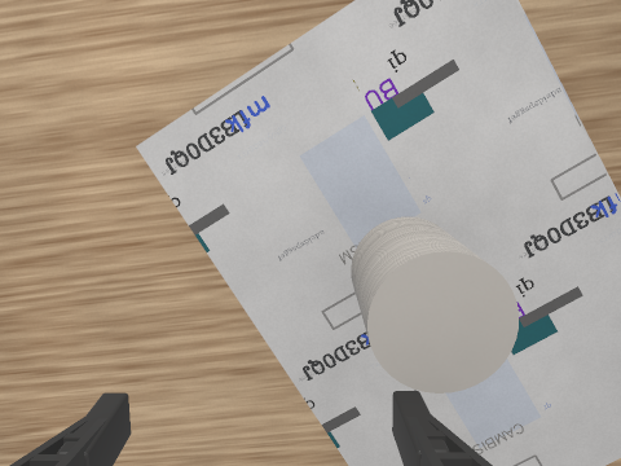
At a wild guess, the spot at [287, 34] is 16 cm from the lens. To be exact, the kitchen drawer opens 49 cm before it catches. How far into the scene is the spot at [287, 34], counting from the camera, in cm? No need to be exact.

18 cm

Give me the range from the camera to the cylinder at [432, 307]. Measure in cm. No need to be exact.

13 cm

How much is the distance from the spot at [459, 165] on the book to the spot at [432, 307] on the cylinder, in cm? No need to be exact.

6 cm

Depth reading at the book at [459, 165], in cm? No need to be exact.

17 cm

